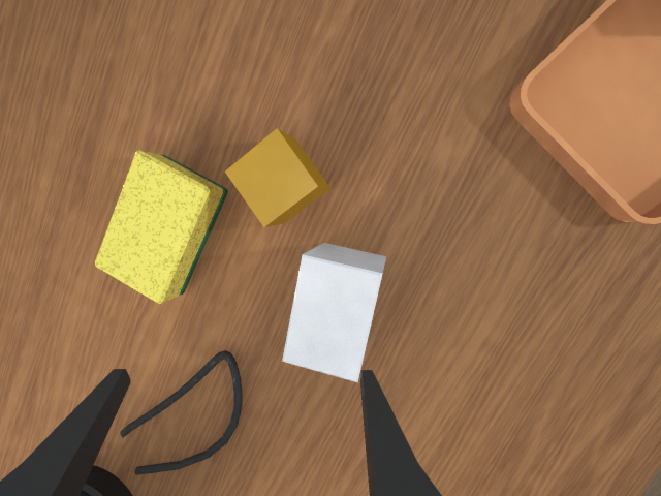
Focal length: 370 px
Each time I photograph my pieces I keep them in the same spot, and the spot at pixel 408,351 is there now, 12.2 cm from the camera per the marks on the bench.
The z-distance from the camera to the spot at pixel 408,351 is 12.2 cm.
